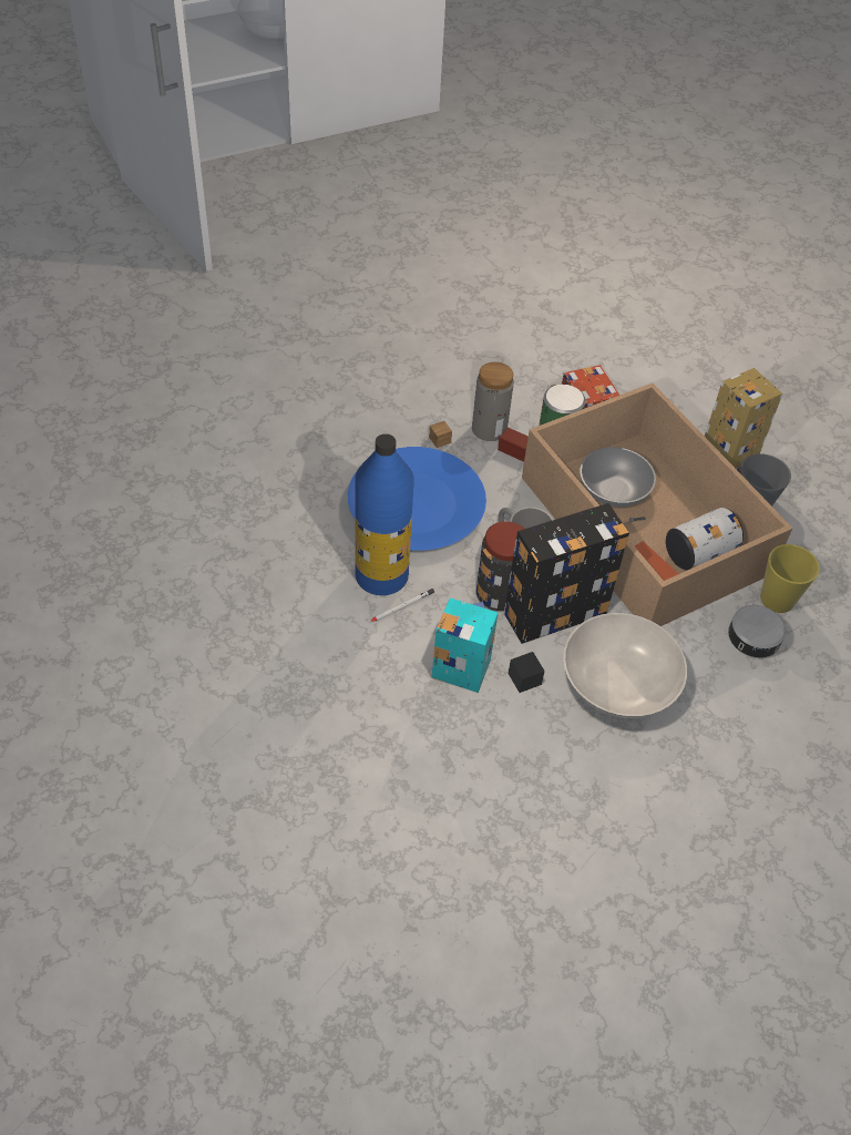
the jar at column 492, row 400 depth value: 206 centimeters
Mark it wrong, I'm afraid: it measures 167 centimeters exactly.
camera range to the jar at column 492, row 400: 167 centimeters
